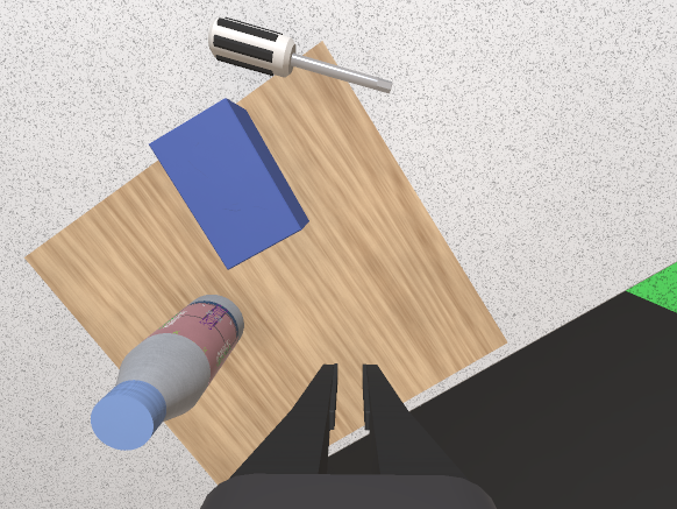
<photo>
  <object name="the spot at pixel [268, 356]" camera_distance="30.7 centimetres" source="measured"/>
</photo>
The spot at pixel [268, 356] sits 30.7 centimetres from the camera.
